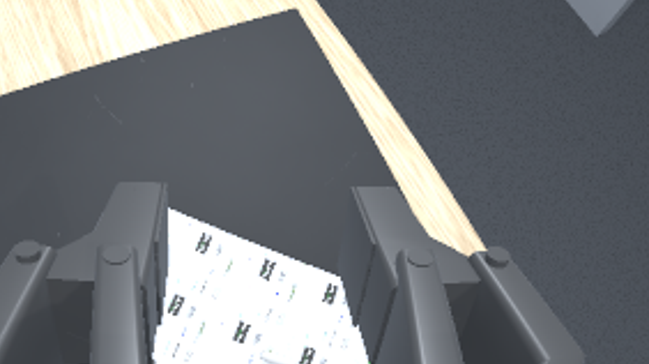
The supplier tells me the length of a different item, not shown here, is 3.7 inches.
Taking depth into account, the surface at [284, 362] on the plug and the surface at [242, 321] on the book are 1.7 inches apart.
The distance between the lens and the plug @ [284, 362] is 15.1 inches.
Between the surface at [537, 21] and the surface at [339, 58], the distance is 51.1 inches.
